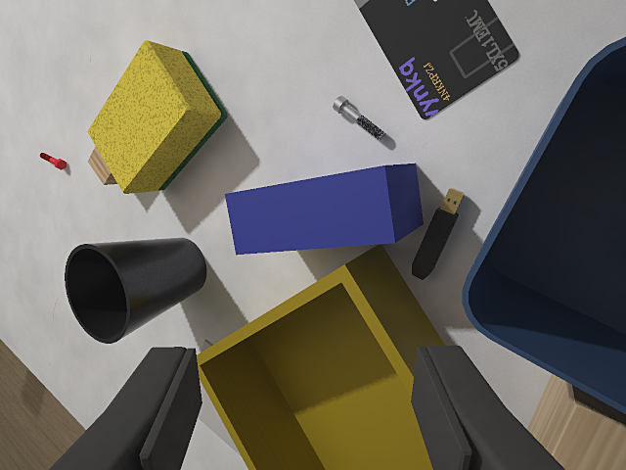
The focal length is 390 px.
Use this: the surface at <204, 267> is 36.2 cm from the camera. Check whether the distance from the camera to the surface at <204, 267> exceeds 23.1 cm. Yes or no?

Yes

